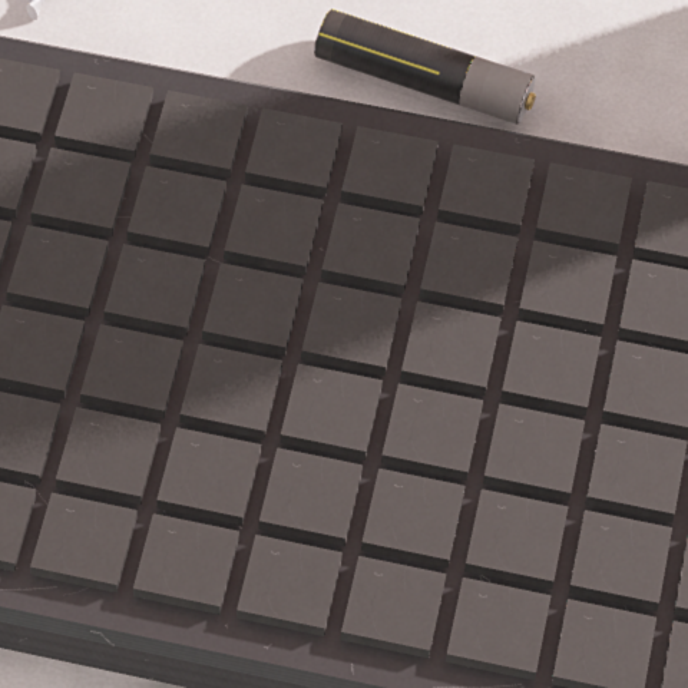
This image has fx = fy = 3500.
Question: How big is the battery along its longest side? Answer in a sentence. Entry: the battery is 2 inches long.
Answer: The true length of the battery, not its pixel size, is 2 inches.

